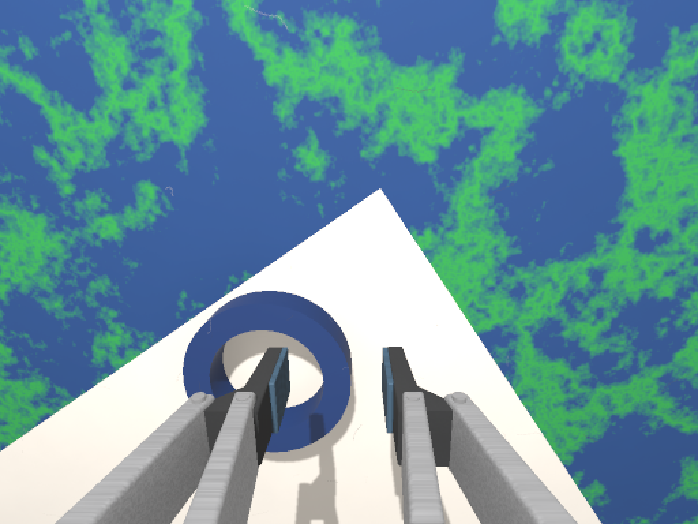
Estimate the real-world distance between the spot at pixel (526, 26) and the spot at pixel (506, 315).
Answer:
17.3 centimetres
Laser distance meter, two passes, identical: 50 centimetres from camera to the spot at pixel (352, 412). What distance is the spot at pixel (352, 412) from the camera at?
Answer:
50 centimetres
